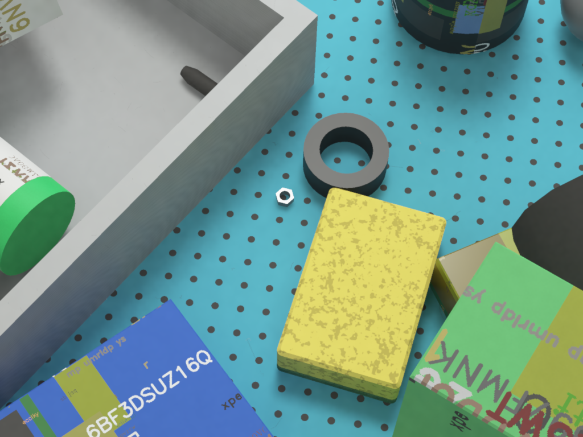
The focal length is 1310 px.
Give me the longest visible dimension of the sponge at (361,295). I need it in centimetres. ~11 centimeters
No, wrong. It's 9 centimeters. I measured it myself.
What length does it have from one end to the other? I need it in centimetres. 9 centimeters
